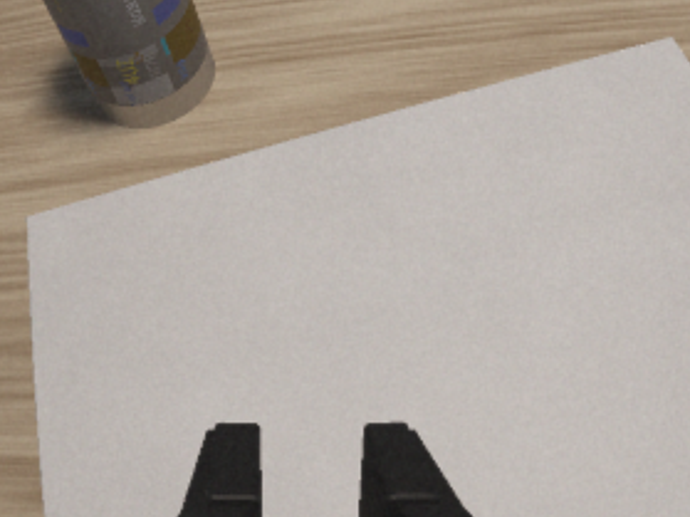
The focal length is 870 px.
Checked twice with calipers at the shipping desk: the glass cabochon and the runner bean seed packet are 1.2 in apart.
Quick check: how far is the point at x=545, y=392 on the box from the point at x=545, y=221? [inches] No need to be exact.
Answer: 2 in
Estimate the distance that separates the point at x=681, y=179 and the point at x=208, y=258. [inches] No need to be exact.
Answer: 6 in
